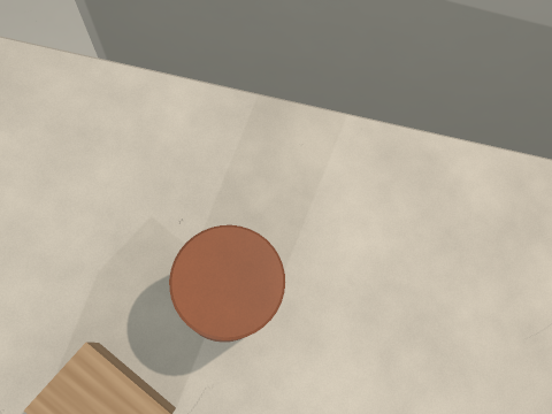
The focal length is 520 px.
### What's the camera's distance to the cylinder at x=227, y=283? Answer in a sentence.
The depth is 23 cm.

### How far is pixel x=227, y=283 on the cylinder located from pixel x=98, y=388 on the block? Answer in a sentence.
My estimate is 8.2 cm.

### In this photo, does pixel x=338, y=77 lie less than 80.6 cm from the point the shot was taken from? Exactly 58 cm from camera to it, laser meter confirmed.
Yes.

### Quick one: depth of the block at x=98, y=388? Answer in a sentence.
That's 24.7 cm.

